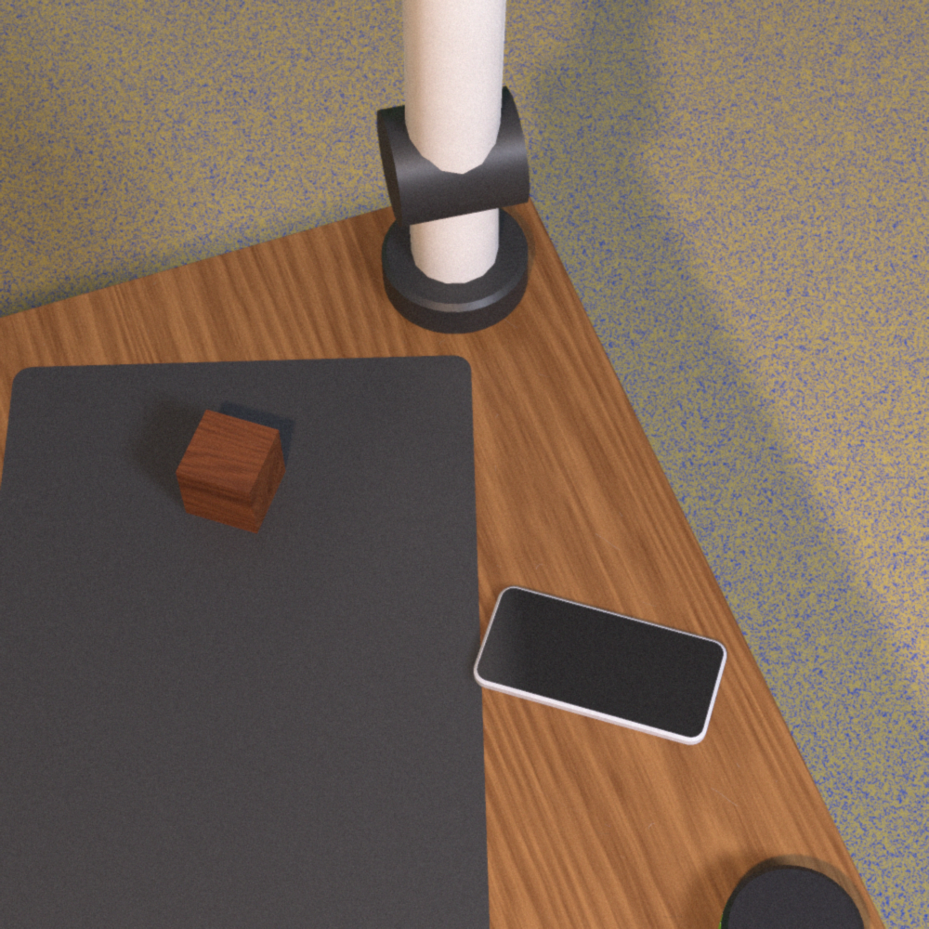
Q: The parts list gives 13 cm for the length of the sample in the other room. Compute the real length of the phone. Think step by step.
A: Depth ≈ 128.9 cm
Edges: (486, 633), (715, 696)
Span in pixels = sqrt((715 - 486)^2 + (696 - 633)^2) = 238 px
Focal length ≈ 1990 px
True span = depth * span in pixels / focal length = 128.9 * 238 / 1990 = 15.4 cm
